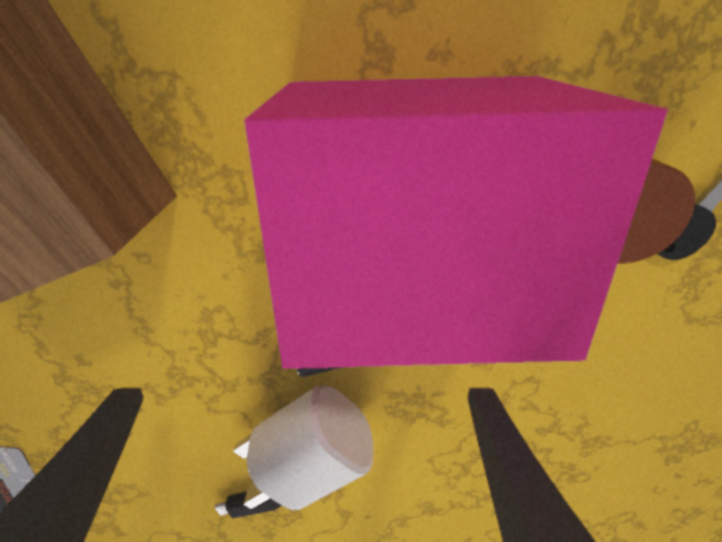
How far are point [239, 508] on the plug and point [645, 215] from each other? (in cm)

approx. 22 cm

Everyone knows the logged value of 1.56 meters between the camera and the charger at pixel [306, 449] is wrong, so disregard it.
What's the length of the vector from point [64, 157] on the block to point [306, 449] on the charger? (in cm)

approx. 12.1 cm

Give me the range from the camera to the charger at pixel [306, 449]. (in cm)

approx. 15.6 cm

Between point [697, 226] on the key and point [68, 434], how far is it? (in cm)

approx. 27.4 cm

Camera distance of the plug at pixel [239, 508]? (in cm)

approx. 21.4 cm

